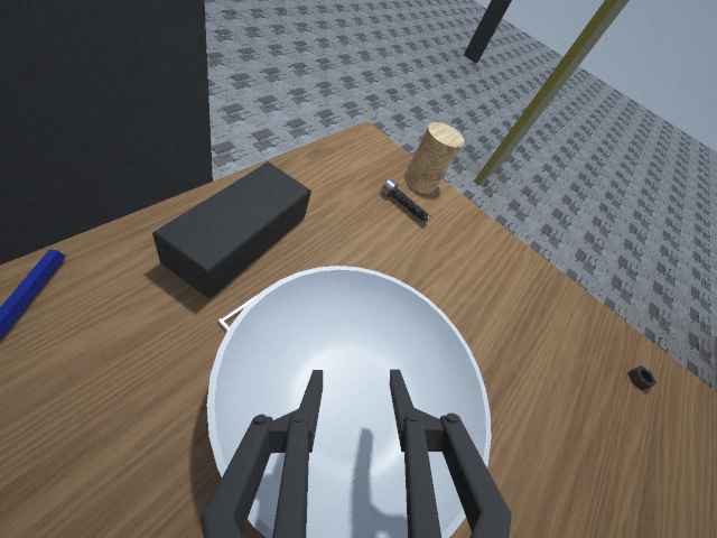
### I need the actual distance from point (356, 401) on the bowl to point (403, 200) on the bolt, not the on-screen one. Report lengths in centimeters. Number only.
18.8

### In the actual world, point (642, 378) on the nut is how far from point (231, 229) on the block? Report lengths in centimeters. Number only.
34

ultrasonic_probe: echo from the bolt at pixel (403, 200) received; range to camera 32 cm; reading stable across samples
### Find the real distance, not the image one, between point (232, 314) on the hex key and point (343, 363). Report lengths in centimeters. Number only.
7.7

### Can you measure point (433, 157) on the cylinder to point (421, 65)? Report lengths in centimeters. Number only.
235.5

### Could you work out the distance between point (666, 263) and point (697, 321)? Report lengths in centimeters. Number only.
33.7

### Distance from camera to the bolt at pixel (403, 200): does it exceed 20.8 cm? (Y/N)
Y

